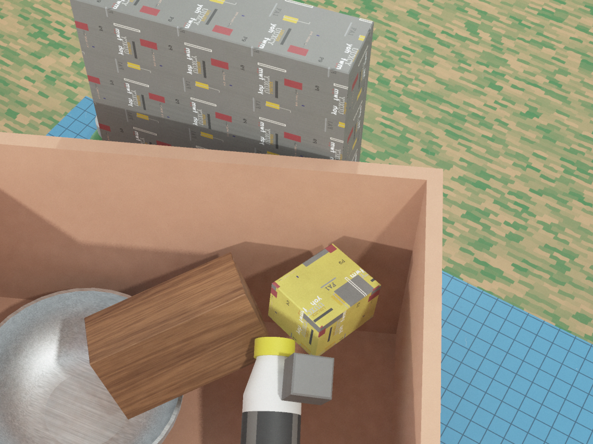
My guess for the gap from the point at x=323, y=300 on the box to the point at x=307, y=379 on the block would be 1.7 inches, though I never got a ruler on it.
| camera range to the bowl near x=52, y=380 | 31.3 inches |
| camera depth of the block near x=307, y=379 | 25.4 inches |
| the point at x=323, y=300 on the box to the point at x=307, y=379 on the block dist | 2.3 inches |
